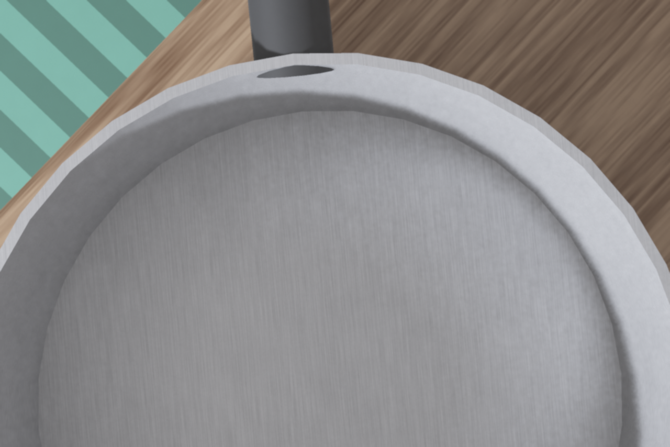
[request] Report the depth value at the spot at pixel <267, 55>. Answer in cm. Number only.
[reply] 55
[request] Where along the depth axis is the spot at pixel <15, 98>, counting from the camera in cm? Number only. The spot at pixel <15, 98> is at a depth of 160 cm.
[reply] 160
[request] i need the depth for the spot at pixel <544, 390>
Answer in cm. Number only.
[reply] 65
